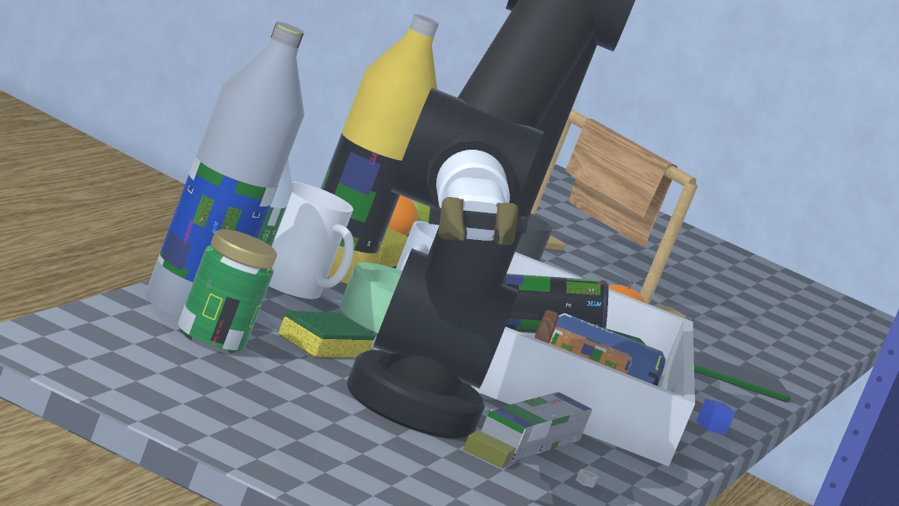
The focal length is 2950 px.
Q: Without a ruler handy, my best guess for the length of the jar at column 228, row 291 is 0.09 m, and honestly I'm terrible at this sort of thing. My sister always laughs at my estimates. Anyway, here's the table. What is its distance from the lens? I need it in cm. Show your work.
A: True size ≈ 11.9 cm
Edges: (207, 347), (249, 235)
Apparent size = √((249 − 207)² + (347 − 235)²) = 120 px
Depth = focal length × true size / apparent size = 2950 × 11.9 / 120 = 292.5 cm
